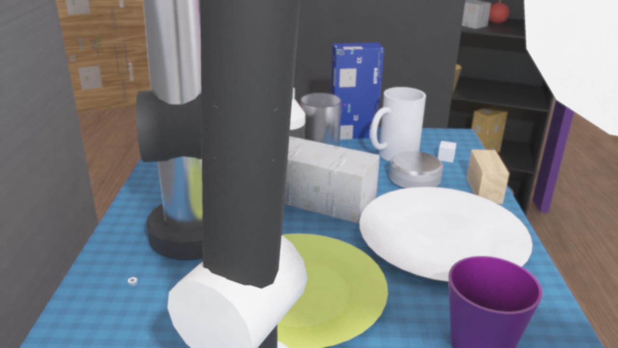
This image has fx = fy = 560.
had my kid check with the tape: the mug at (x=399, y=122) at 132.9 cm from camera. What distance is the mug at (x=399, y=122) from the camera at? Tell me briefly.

The depth is 132.9 cm.

